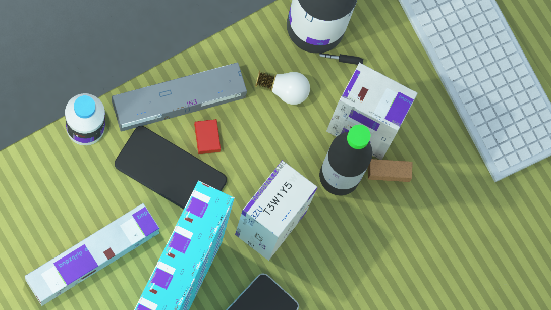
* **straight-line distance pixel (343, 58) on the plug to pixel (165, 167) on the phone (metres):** 0.31
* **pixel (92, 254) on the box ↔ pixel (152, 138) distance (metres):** 0.2
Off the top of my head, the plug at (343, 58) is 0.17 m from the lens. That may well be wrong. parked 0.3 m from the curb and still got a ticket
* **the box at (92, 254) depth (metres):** 2.76
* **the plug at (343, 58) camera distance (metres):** 2.89
